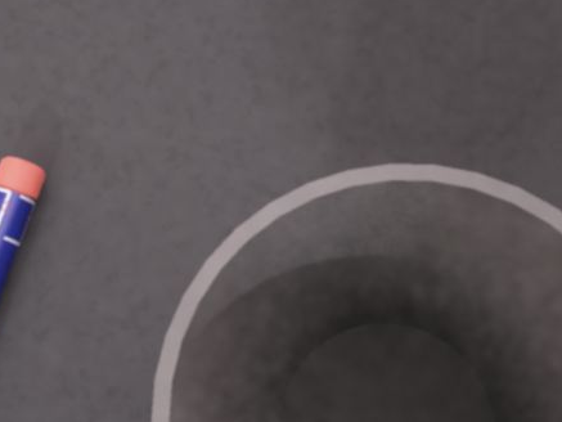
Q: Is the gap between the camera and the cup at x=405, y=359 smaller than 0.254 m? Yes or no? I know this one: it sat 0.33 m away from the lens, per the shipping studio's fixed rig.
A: No.
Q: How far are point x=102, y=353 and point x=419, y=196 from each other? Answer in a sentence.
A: The segment joining point x=102, y=353 and point x=419, y=196 has a length of 0.163 m.
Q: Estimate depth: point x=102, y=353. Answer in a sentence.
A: Measured from the camera, point x=102, y=353 is 0.343 m away.
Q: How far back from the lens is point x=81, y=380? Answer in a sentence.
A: The range from the camera to point x=81, y=380 is 0.341 m.
